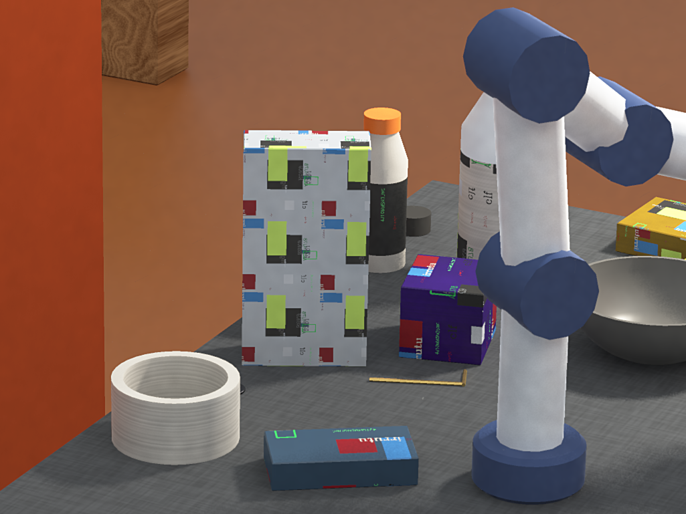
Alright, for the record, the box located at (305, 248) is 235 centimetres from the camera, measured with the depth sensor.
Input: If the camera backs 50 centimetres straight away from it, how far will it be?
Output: 285 centimetres
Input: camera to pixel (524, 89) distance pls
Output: ~206 centimetres
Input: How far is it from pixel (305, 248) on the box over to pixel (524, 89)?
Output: ~34 centimetres
